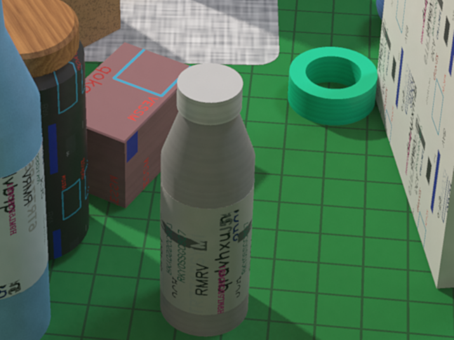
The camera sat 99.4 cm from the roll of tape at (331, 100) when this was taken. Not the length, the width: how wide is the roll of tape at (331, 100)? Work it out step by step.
Distance from the camera = 99.4 cm (as stated)
Edge pixels: (289, 81), (375, 90)
Size in pixels = sqrt((375 - 289)^2 + (90 - 81)^2) = 86 px
Focal length: about 1740 px
Actual size = distance from the camera * size in pixels / focal length = 99.4 * 86 / 1740 = 4.9 cm
